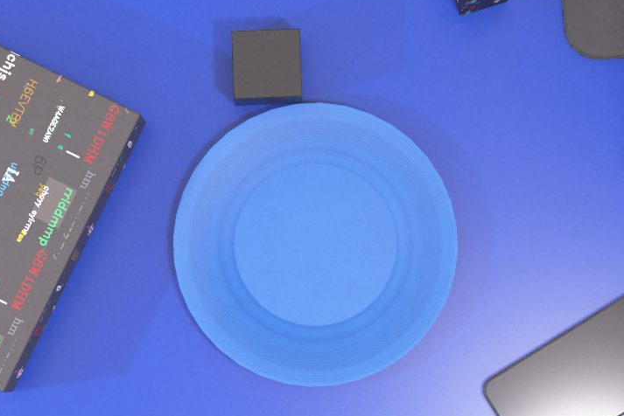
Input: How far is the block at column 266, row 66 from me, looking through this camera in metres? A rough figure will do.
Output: 1.9 m from the camera.
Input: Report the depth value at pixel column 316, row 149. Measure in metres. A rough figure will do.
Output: It's roughly 1.9 m from the lens.
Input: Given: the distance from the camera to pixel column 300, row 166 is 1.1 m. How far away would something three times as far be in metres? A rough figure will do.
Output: It works out to 3.3 m.
